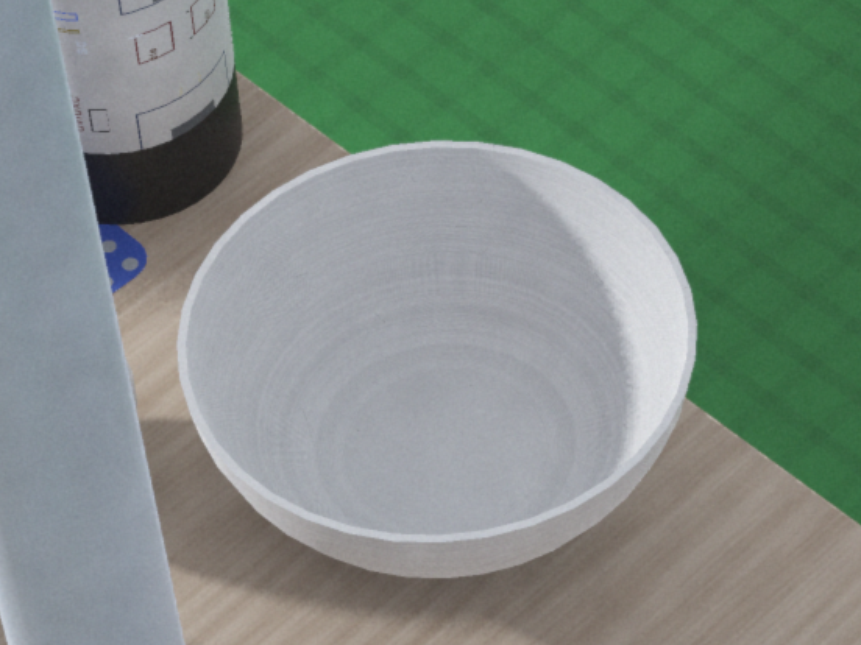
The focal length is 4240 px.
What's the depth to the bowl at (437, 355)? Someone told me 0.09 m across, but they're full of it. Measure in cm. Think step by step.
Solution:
Actual size ≈ 17.9 cm
Edges: (208, 449), (679, 261)
Apparent size = √((679 − 208)² + (449 − 261)²) = 507 px
Depth = focal length × actual size / apparent size = 4240 × 17.9 / 507 = 149.7 cm
